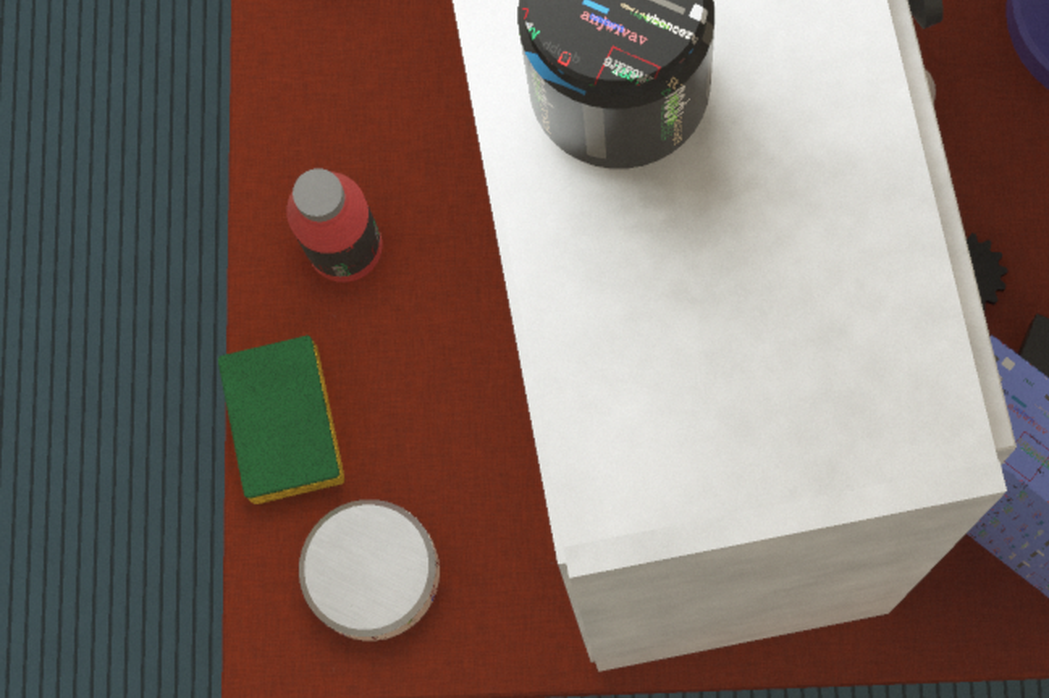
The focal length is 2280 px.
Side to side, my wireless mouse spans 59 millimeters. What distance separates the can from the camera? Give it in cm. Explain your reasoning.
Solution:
True span ~ 8.6 cm
Edges: (299, 569), (438, 569)
Span in pixels = 438 - 299 = 139 px
Depth = focal length * true span / span in pixels = 2280 * 8.6 / 139 = 141.1 cm
